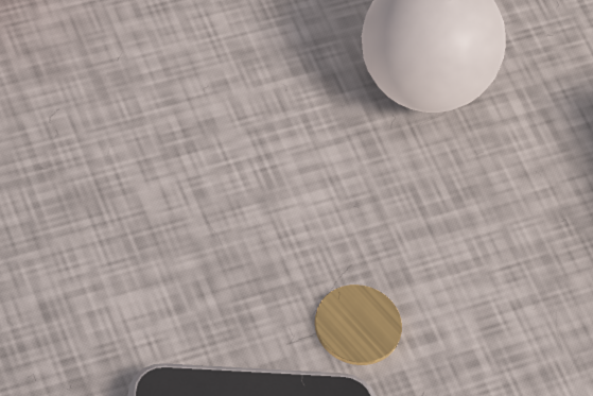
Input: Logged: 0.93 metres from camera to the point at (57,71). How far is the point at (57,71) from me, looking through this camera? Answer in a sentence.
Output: The camera is 0.93 metres from the point at (57,71).
